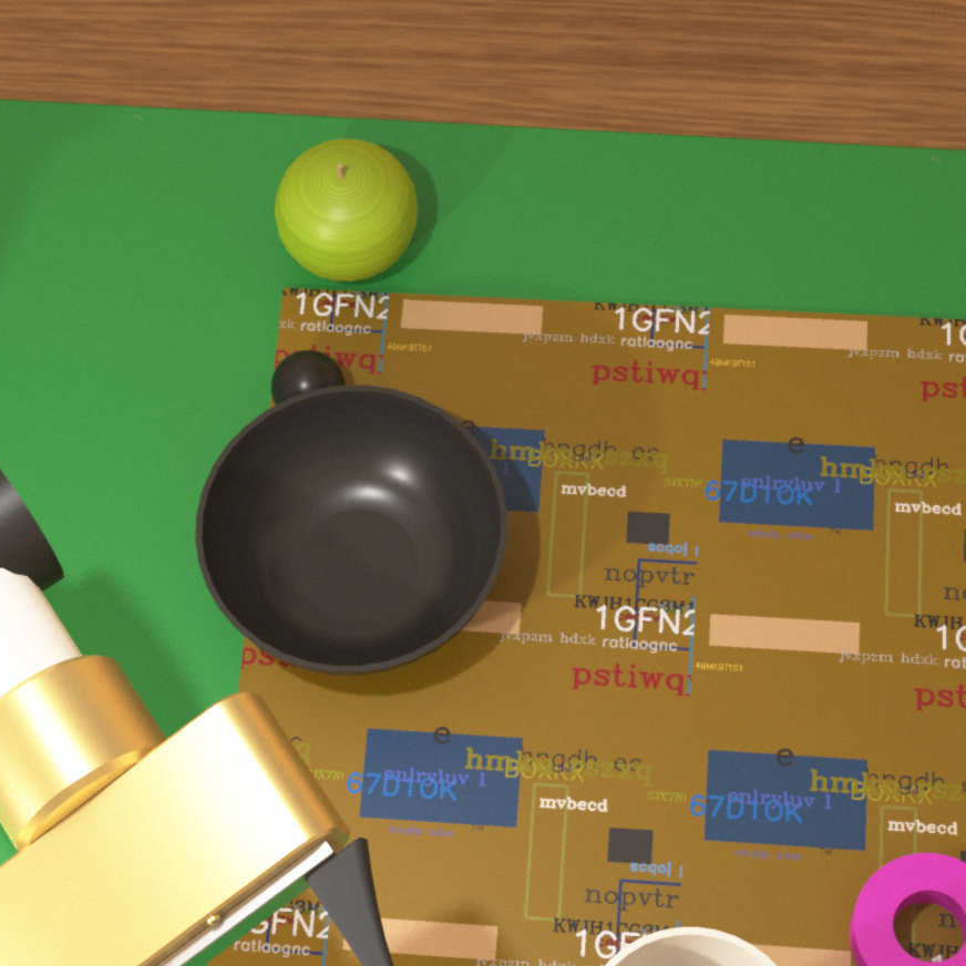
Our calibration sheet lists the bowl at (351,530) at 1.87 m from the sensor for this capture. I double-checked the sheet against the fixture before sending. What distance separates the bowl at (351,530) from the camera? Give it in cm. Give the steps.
Depth ≈ 187.0 cm (your figure)
Answer: 187.0 cm
